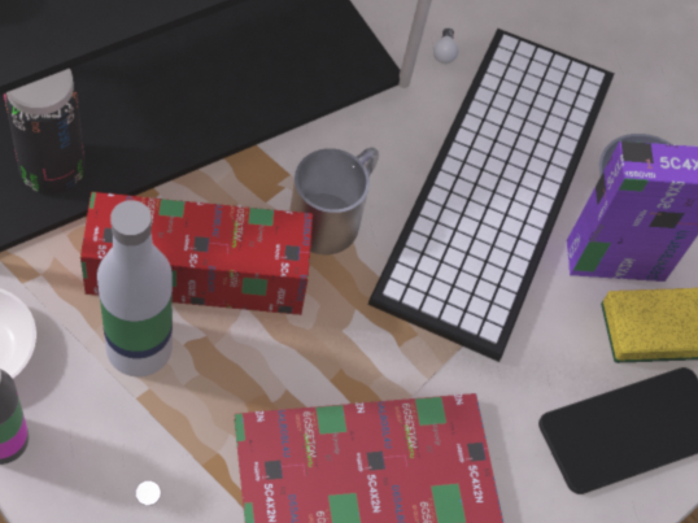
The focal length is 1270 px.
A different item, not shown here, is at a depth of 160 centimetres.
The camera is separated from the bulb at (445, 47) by 131 centimetres.
